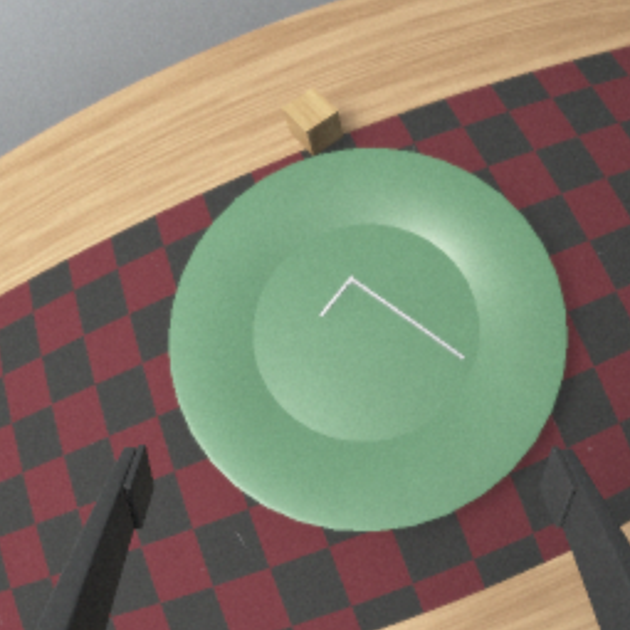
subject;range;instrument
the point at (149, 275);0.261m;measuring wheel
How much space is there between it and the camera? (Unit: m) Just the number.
0.261

